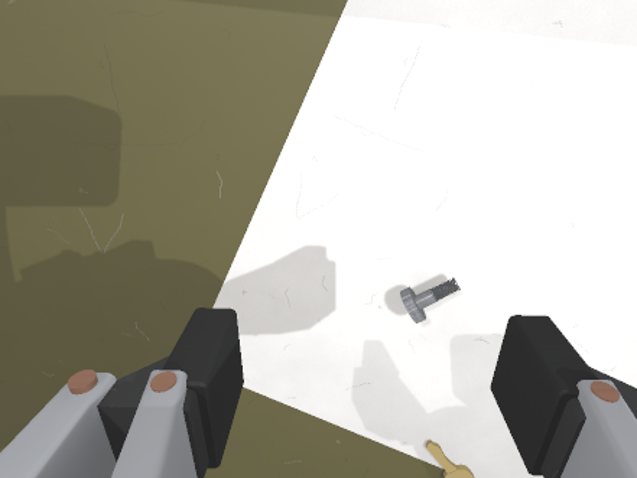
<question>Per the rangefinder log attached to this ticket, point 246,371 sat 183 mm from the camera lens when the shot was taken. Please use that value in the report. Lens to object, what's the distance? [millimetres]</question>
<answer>183 mm</answer>
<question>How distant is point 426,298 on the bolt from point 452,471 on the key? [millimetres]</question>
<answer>about 111 mm</answer>
